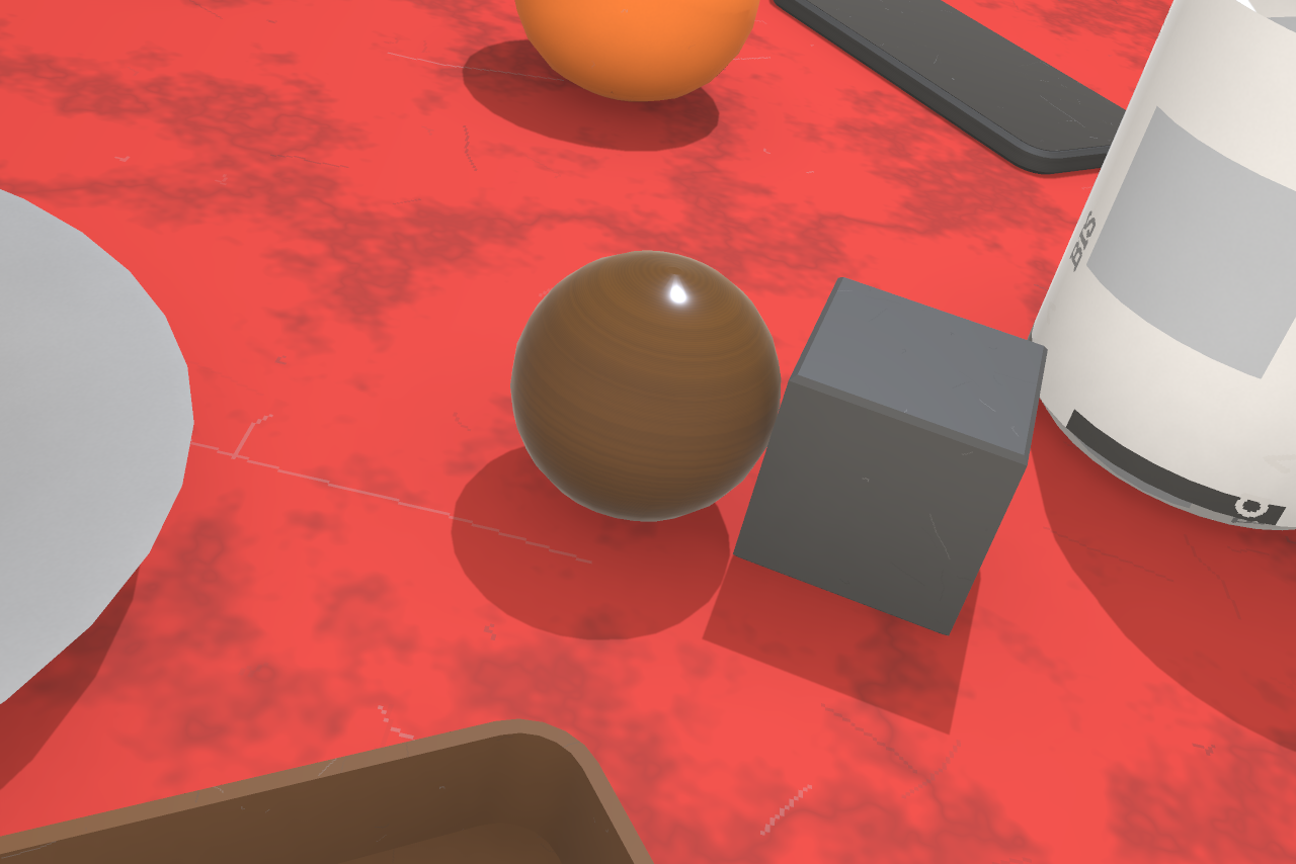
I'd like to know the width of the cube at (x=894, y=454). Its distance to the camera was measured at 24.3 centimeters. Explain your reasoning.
Distance ≈ 24.3 cm (as stated)
Endpoints: (778, 409), (1012, 497)
Span in pixels = √((1012 − 778)² + (497 − 409)²) = 250 px
Focal length ≈ 1400 px
True span = distance × span in pixels / focal length = 24.3 × 250 / 1400 = 4.3 cm
